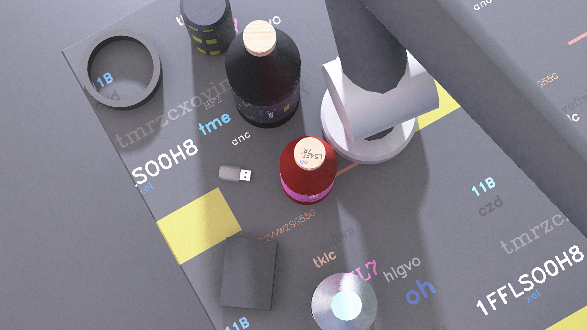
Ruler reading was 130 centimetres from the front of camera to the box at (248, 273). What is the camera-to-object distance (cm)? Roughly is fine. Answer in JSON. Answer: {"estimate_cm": 130}
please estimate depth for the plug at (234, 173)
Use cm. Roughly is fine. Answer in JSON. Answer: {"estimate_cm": 134}
